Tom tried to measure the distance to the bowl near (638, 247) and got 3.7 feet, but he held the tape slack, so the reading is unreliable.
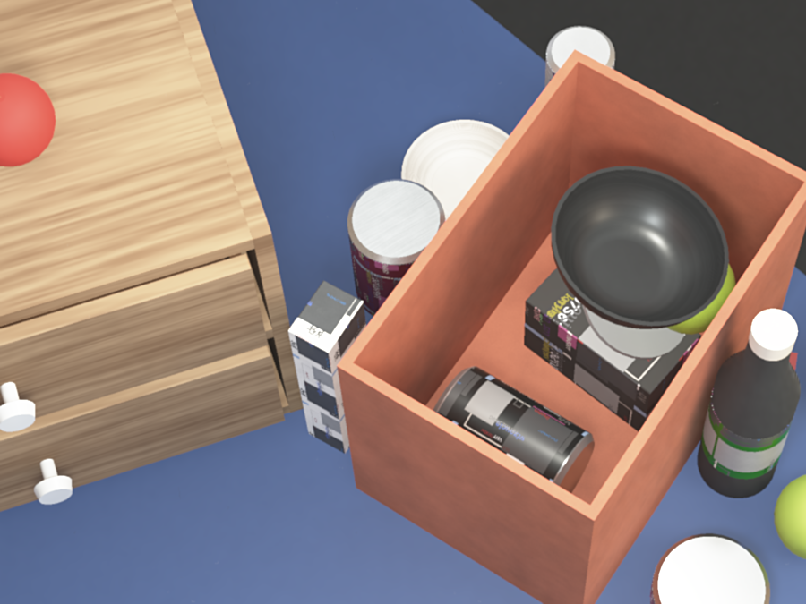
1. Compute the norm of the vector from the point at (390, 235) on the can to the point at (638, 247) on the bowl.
0.6 feet
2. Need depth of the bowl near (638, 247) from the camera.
4.7 feet
